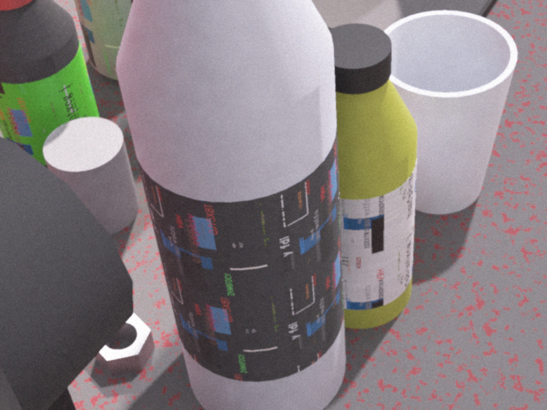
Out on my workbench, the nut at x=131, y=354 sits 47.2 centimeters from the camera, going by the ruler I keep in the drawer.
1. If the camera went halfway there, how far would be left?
23.6 centimeters.
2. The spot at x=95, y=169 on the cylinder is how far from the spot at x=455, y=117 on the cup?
18.4 centimeters.
